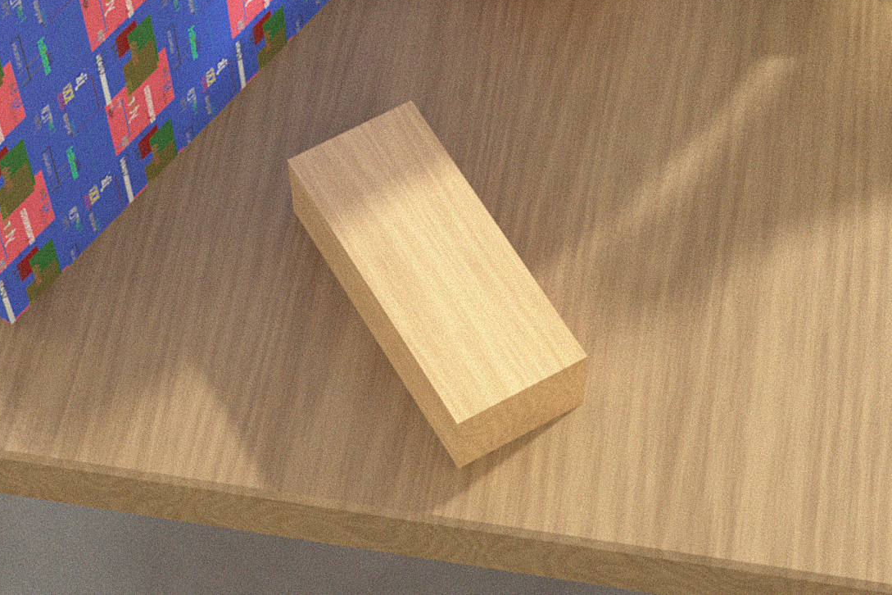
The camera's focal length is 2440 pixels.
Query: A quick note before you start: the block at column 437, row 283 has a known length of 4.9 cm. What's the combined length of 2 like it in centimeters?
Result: That would be 9.8cm.
